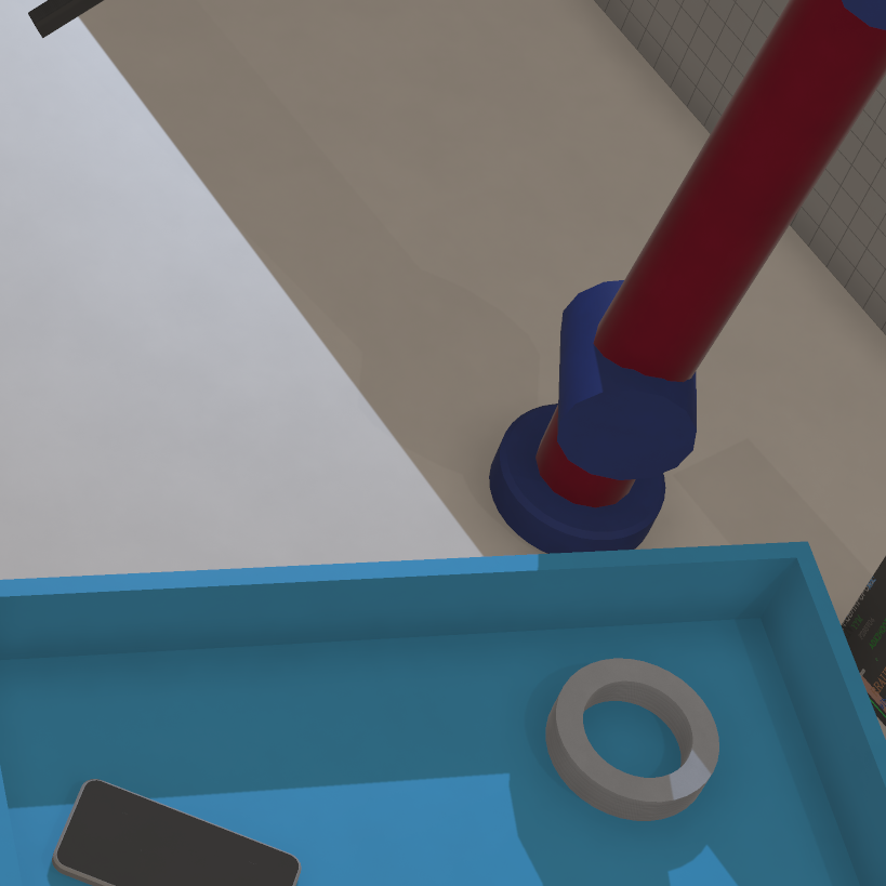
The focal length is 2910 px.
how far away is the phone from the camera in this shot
Approx. 5.9ft

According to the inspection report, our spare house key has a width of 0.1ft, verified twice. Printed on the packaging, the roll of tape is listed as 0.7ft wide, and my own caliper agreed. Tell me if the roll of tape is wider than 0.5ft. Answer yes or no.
Yes

